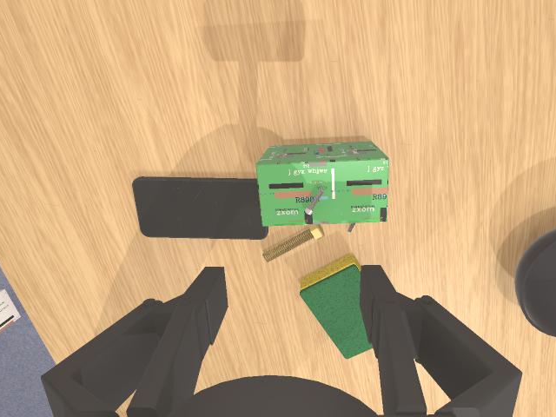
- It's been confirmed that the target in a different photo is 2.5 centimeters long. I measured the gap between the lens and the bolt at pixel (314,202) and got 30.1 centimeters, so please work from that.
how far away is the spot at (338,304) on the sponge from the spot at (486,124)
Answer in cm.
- 28.2 cm
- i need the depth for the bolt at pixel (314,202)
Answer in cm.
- 30.1 cm
